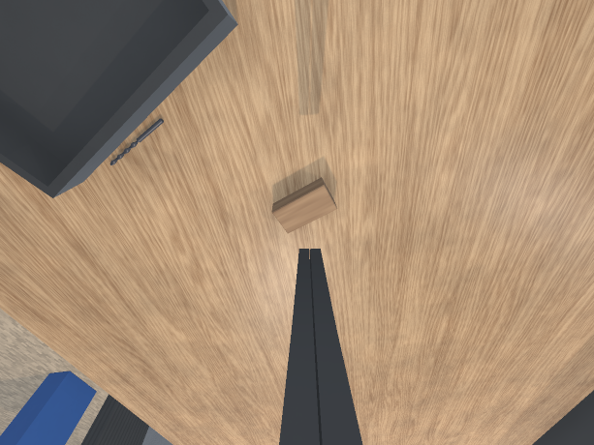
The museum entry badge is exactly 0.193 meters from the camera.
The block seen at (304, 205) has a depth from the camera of 0.2 meters.
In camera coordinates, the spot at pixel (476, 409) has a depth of 0.484 meters.
